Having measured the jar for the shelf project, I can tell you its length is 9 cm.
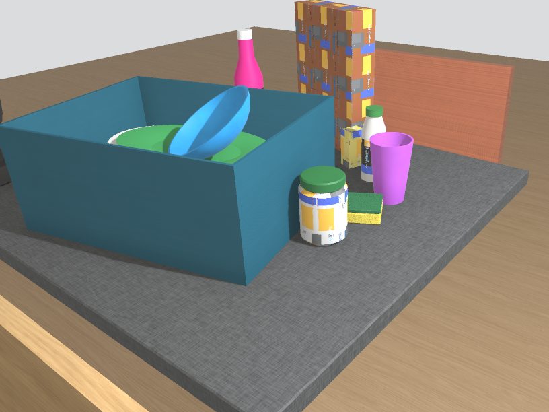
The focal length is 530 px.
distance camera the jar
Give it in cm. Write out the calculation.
Physical size: about 9.0 cm (your figure)
Edge pixels: (322, 165), (322, 245)
Apparent size = 245 - 165 = 80 px
Depth = focal length * physical size / apparent size = 530 * 9.0 / 80 = 59.6 cm
